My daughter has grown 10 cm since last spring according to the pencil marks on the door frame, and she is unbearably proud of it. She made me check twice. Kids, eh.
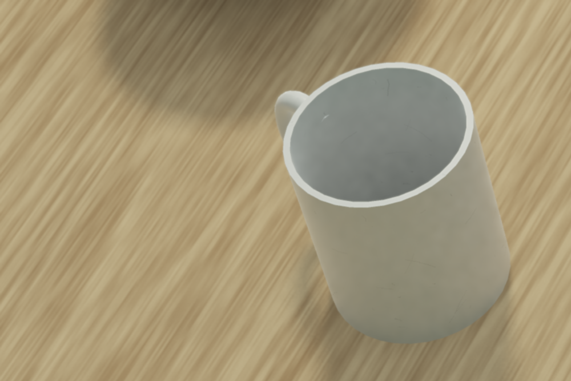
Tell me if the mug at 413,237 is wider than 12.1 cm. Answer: no
